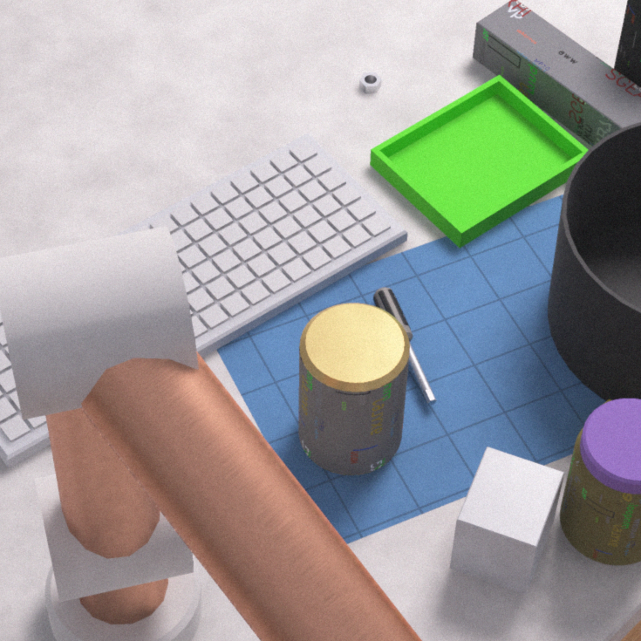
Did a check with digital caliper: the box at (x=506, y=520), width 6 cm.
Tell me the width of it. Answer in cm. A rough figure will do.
6 cm
